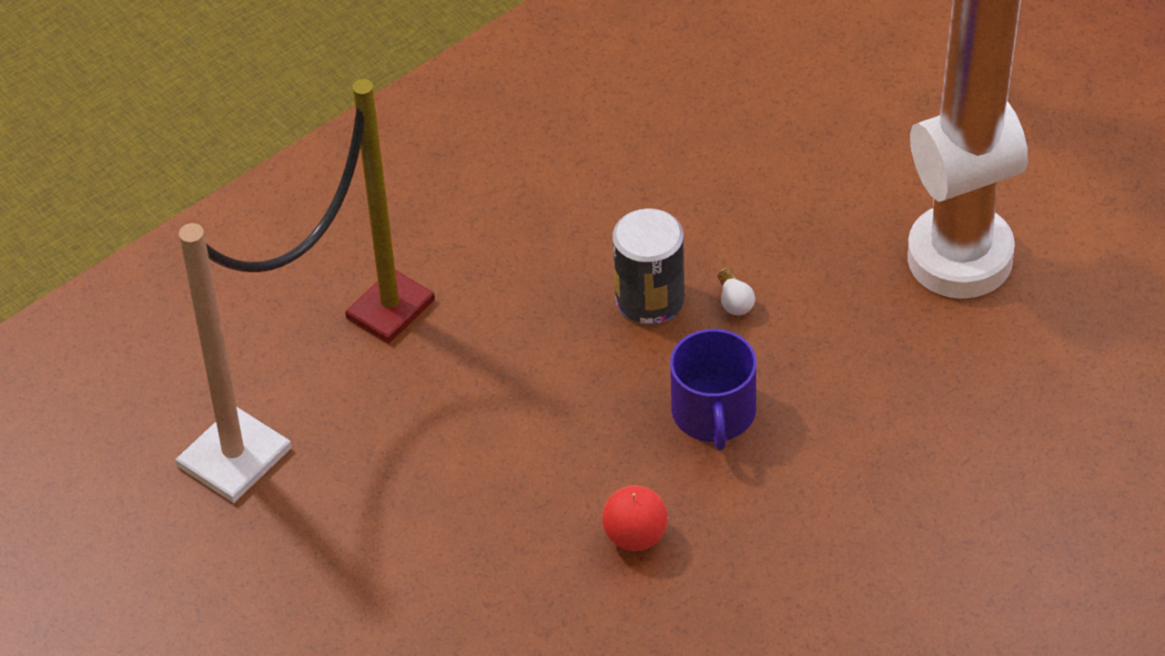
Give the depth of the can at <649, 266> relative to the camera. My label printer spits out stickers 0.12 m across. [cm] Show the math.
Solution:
True size ≈ 7.3 cm
Edge pixels: (614, 267), (683, 265)
Size in the image = √((683 − 614)² + (267 − 265)²) = 69 px
Focal length ≈ 3330 px
Depth = focal length × true size ÷ size in the image = 3330 × 7.3 ÷ 69 = 352.3 cm
